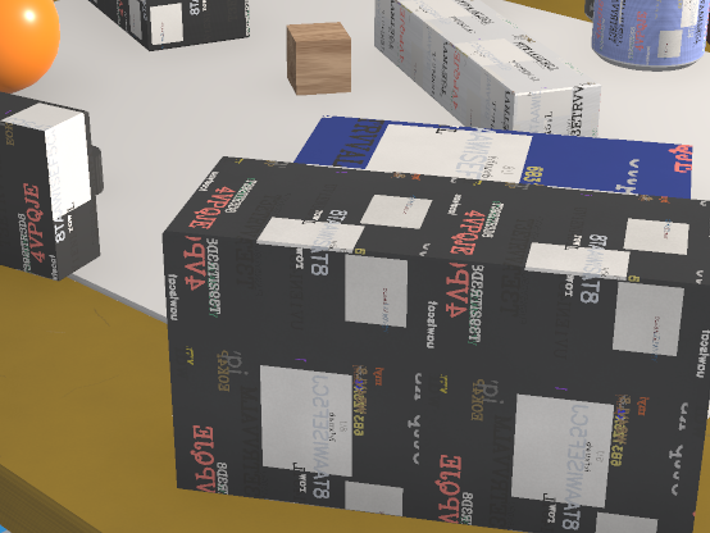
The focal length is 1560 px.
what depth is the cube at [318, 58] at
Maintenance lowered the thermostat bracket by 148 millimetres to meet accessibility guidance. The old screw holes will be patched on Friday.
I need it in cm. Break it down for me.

Actual span ≈ 3.4 cm
Opposite edges: (288, 59), (351, 57)
Span in pixels = √((351 - 288)² + (59 - 57)²) = 63 px
Depth = focal length · actual span / span in pixels = 1560 · 3.4 / 63 = 84.2 cm
